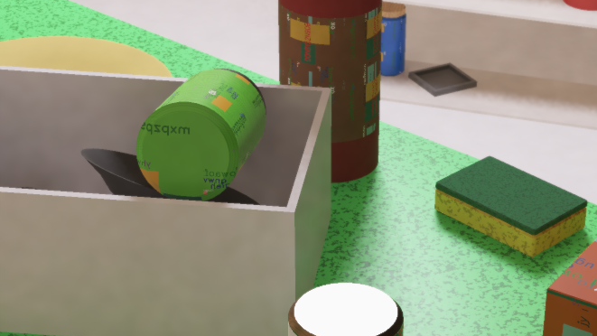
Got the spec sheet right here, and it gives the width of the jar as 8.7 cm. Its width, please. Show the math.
Physical span = 8.7 cm (given)
So the width is 8.7 cm.
